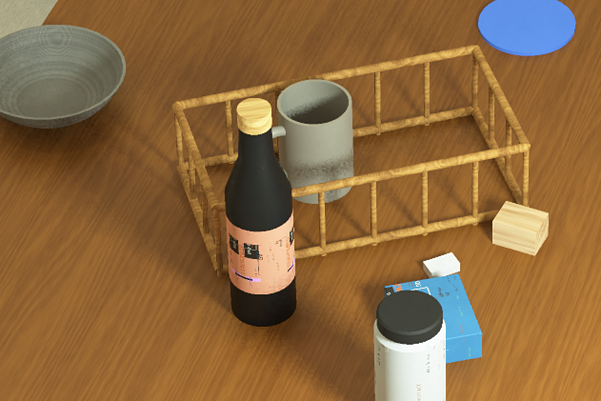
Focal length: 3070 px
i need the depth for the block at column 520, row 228 About 2.85 m.
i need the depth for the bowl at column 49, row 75 It's 3.08 m away.
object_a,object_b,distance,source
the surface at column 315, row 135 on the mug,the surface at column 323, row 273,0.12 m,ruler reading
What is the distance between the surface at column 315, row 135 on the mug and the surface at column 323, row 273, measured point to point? 0.12 m, going by the figure you gave.
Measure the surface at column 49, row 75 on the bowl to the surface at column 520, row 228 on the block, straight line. It comes to 0.49 m.
